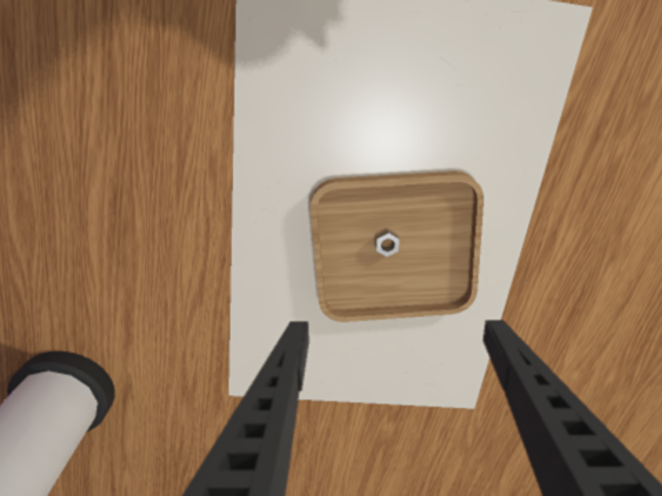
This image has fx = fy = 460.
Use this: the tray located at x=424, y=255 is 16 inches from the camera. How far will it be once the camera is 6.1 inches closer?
9.9 inches.
